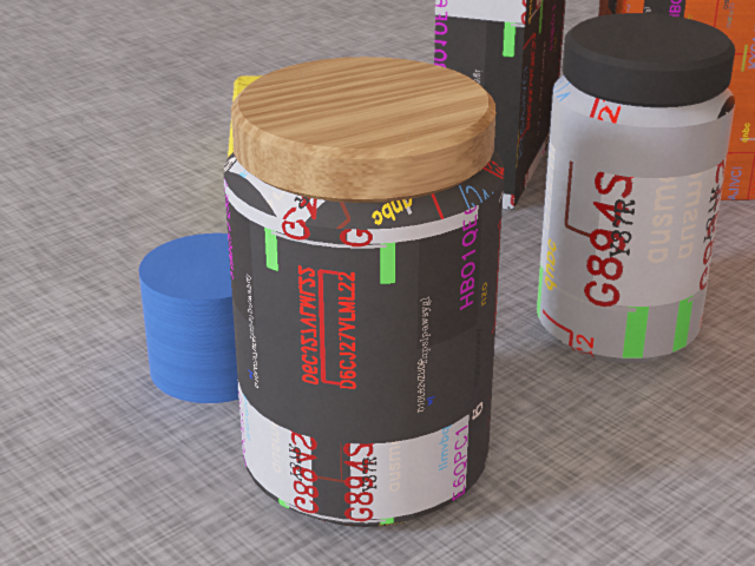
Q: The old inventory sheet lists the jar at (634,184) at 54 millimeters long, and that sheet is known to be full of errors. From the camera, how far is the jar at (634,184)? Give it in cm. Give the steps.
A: Real size ≈ 12.2 cm
Opposite edges: (617, 362), (652, 14)
Size in the image = sqrt((652 - 617)^2 + (362 - 14)^2) = 350 px
Focal length ≈ 1220 px
Depth = focal length * real size / size in the image = 1220 * 12.2 / 350 = 42.5 cm
